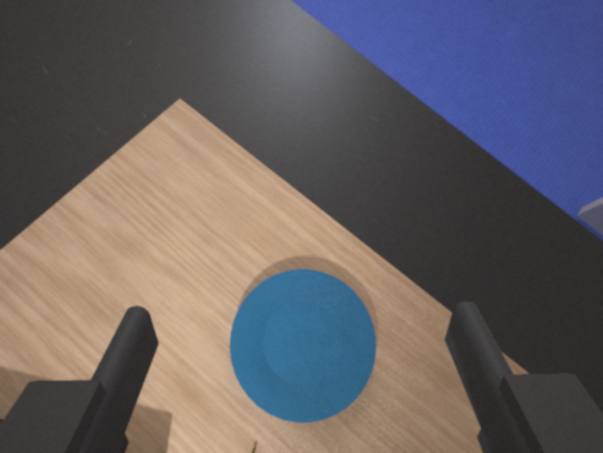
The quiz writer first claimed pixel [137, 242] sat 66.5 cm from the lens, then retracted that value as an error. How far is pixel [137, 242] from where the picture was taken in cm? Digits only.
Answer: 41.7
